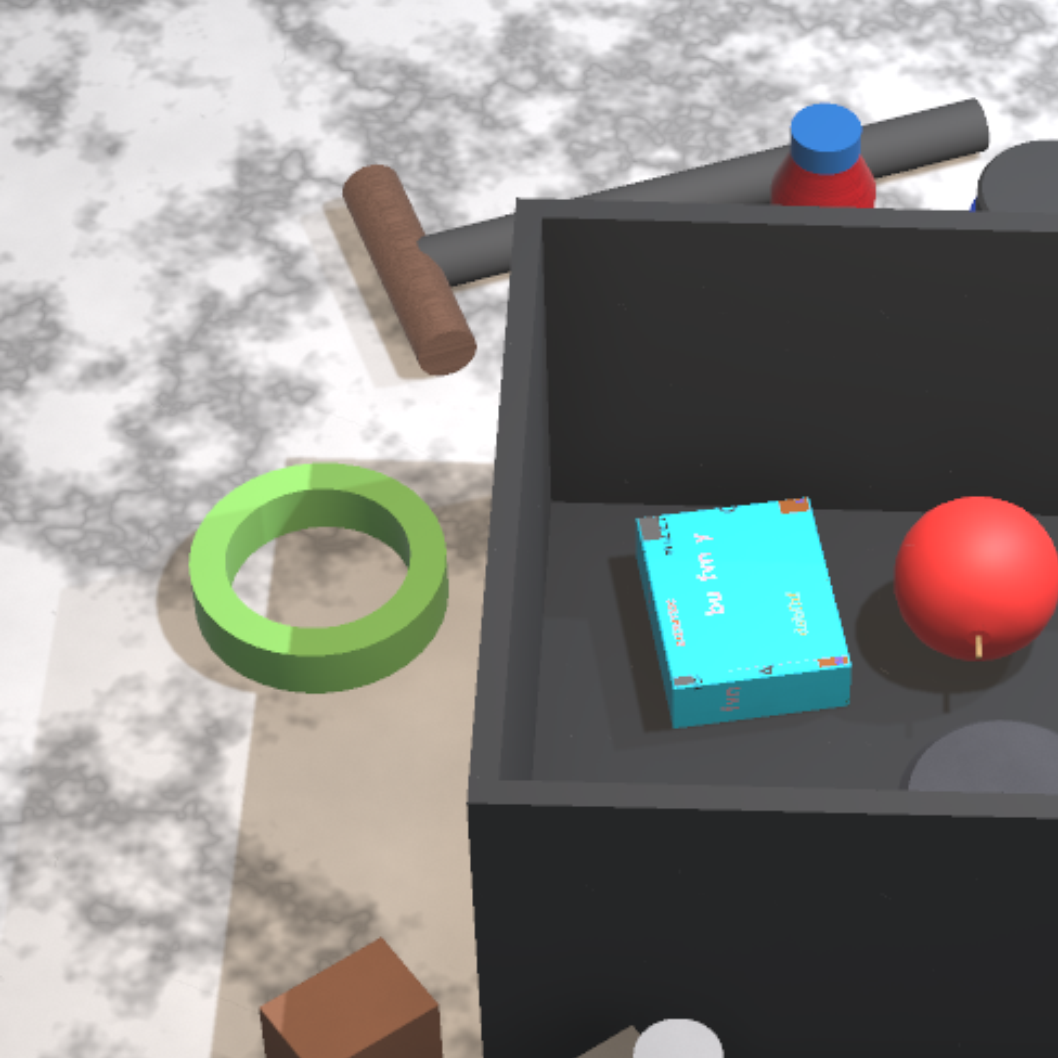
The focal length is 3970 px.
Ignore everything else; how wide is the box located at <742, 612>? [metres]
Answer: 0.07 metres
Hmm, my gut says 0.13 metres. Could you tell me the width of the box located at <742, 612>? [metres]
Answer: 0.07 metres
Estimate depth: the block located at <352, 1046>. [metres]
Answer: 1.45 metres
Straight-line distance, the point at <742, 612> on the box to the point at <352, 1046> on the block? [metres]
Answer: 0.27 metres
